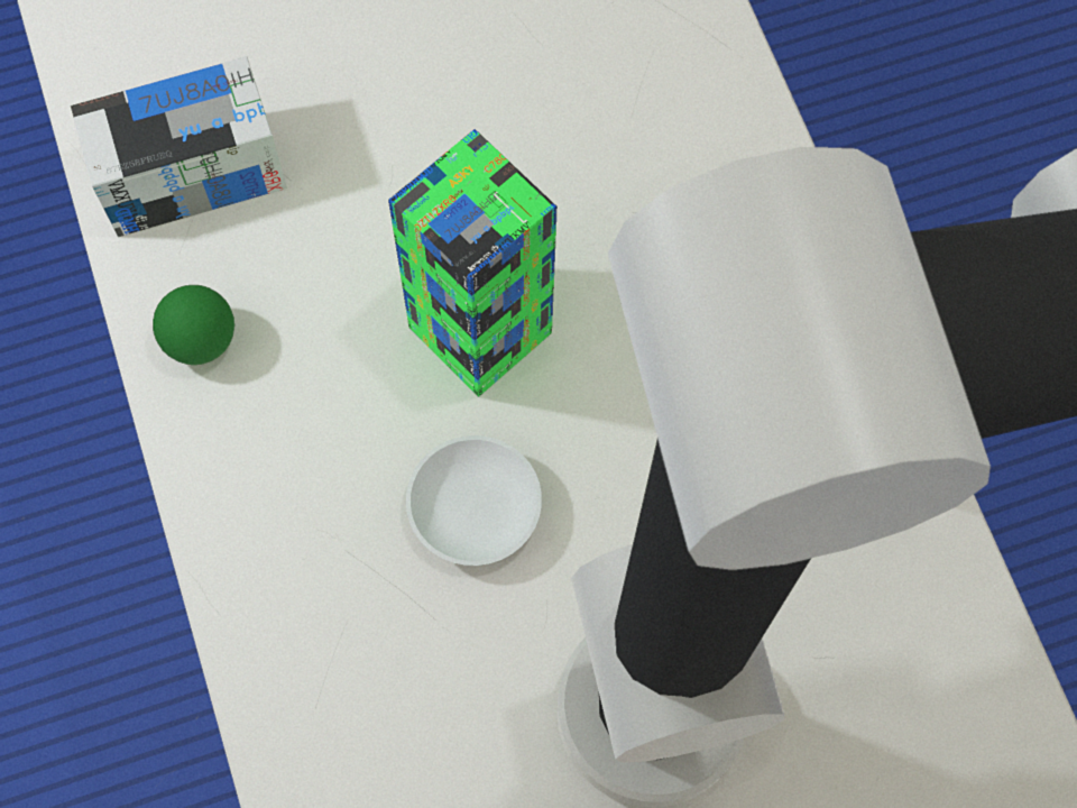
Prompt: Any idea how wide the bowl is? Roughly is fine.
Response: Approximately 9 cm

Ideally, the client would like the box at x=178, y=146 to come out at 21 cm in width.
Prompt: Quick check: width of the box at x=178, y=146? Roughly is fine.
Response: Approximately 12 cm

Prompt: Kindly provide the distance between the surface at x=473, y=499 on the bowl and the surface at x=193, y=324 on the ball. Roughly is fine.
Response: Approximately 22 cm

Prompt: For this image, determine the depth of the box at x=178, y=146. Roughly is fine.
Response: Approximately 113 cm

